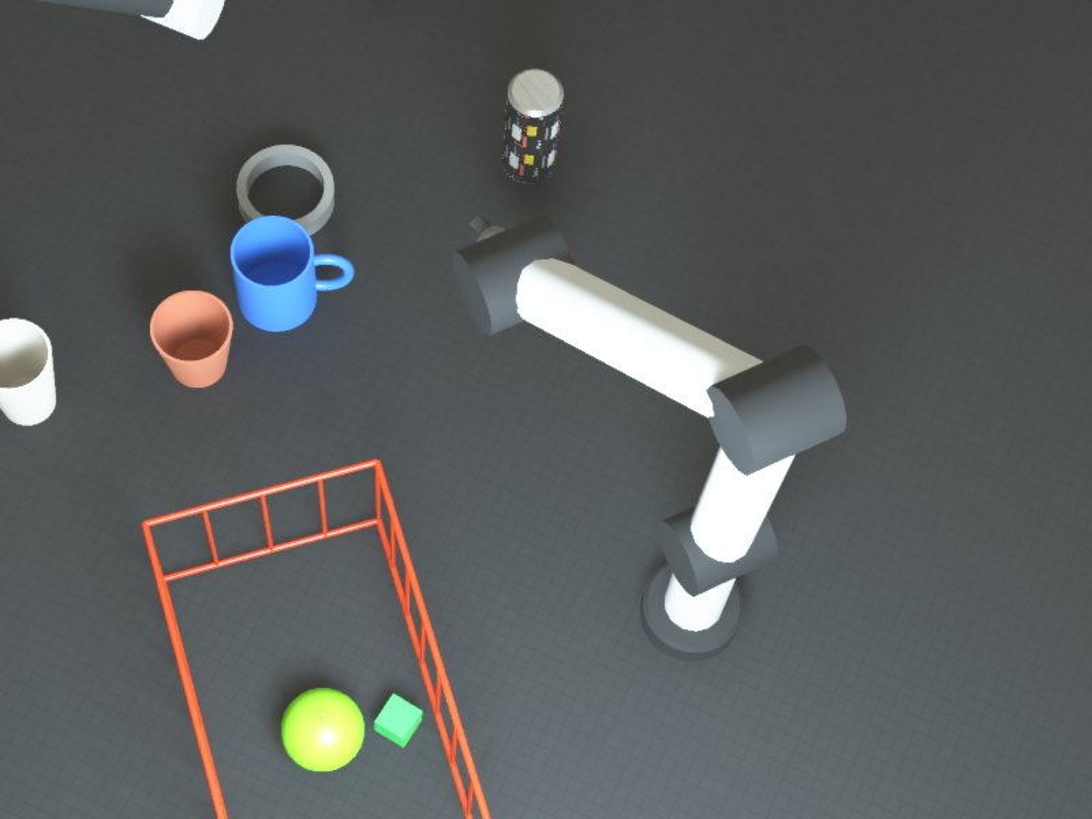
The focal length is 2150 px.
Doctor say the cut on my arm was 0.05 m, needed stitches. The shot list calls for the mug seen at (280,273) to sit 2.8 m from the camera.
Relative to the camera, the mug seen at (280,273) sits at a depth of 2.08 m.
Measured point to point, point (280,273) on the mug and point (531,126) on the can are 0.28 m apart.
